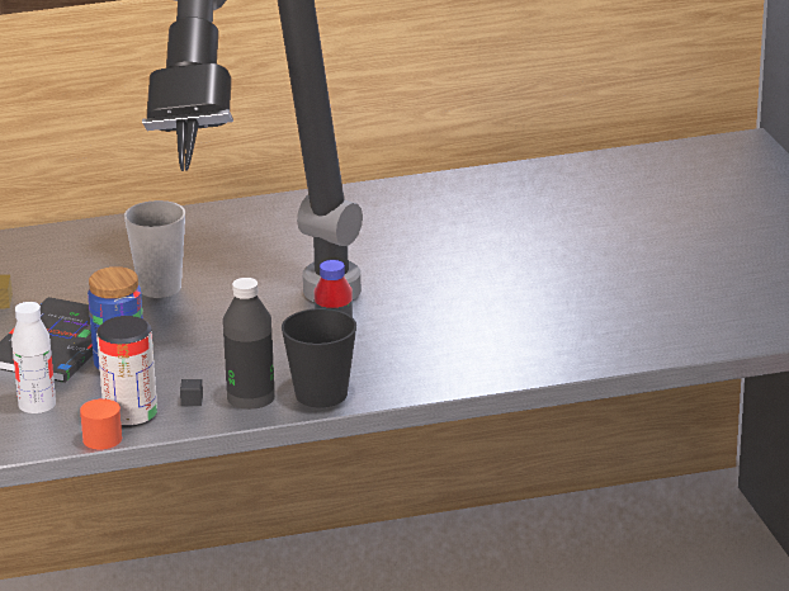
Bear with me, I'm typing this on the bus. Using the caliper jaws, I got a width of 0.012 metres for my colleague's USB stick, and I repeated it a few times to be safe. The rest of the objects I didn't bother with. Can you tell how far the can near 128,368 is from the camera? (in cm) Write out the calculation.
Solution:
True size ≈ 6.4 cm
Opposite edges: (101, 373), (154, 368)
Size in pixels = √((154 - 101)² + (373 - 368)²) = 53 px
Focal length ≈ 2420 px
Distance from the camera = focal length · true size / size in pixels = 2420 · 6.4 / 53 = 292.2 cm
